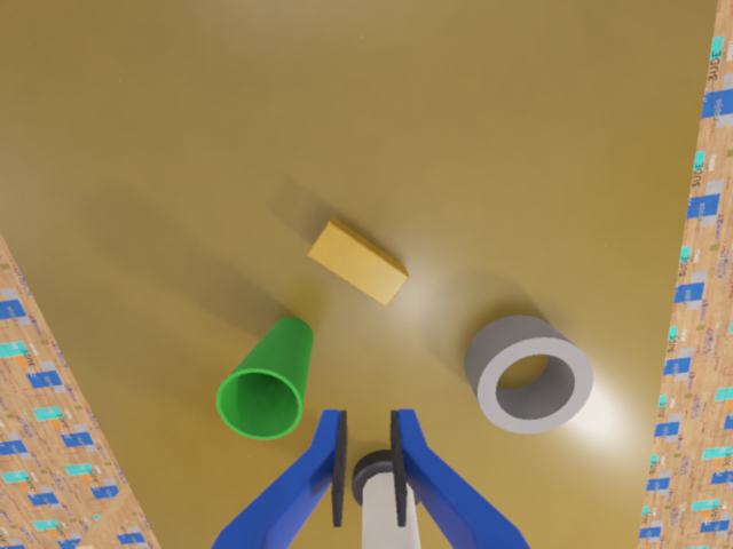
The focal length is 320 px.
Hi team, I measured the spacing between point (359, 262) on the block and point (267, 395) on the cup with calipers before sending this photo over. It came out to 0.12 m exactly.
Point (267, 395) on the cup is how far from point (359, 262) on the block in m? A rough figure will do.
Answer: In the real scene, point (359, 262) on the block and point (267, 395) on the cup are separated by 0.12 m, point to point.
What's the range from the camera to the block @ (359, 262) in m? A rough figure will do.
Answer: The depth of the block @ (359, 262) is 0.23 m.
